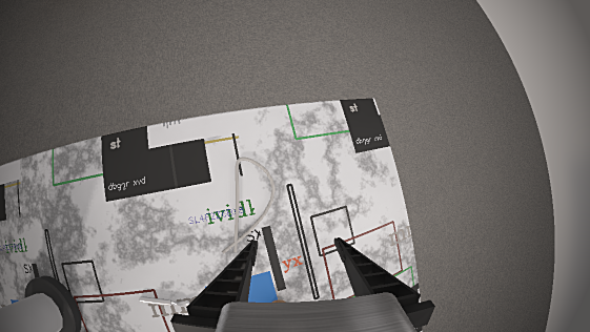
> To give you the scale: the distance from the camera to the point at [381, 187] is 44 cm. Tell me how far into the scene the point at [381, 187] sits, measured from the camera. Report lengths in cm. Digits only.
44
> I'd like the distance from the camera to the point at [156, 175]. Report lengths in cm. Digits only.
32
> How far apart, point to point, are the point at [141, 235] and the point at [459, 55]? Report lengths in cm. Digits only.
331
